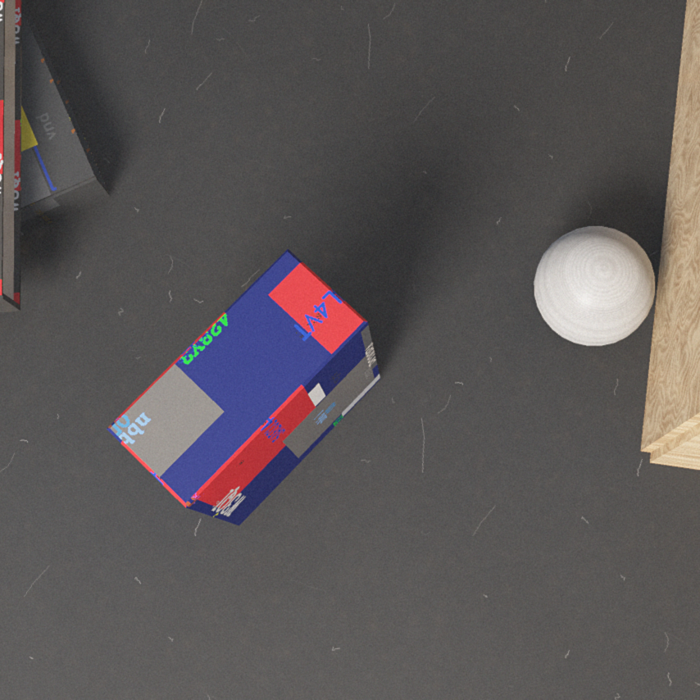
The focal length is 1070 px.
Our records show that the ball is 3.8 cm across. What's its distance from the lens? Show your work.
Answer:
Real size = 3.8 cm (your figure)
Edges: (534, 286), (654, 286)
Apparent size = 654 - 534 = 120 px
Depth = focal length * real size / apparent size = 1070 * 3.8 / 120 = 33.9 cm
